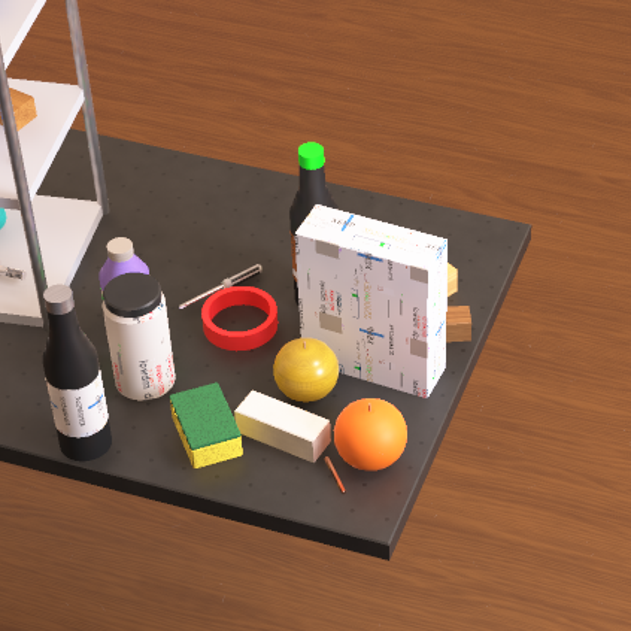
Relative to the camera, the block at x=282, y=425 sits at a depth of 2.02m.
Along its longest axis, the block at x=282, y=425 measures 0.11m.
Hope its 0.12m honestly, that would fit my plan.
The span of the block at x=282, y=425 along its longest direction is 0.11m.
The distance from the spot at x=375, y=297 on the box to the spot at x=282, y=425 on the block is 0.18m.
